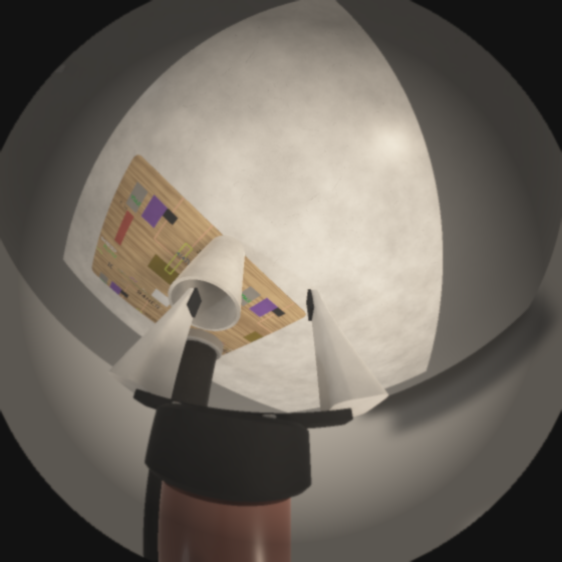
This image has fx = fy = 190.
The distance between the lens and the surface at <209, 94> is 11 centimetres.
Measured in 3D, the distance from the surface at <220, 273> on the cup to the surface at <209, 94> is 17 centimetres.
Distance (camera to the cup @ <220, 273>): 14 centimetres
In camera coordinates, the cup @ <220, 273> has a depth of 14 centimetres.
